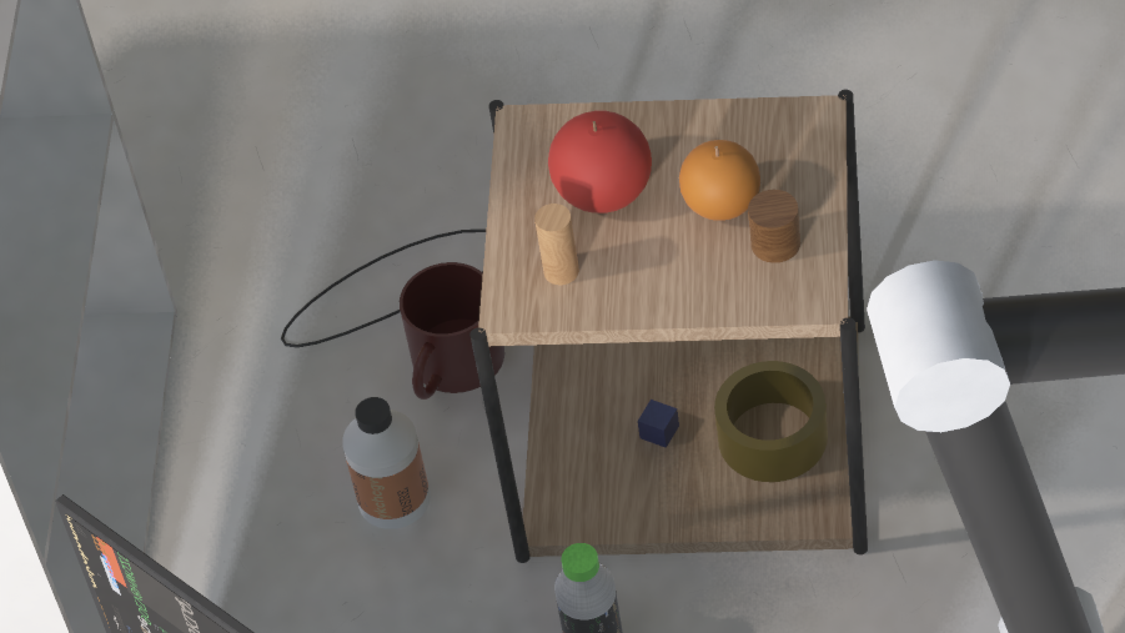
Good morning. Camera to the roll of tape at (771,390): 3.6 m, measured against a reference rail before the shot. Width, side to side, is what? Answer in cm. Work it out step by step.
Distance = 360.0 cm (as stated)
Edges: (717, 426), (825, 416)
Apparent span = sqrt((825 - 717)**2 + (426 - 416)**2) = 108 px
Focal length ~ 3290 px
Physical span = distance * apparent span / focal length = 360.0 * 108 / 3290 = 11.8 cm
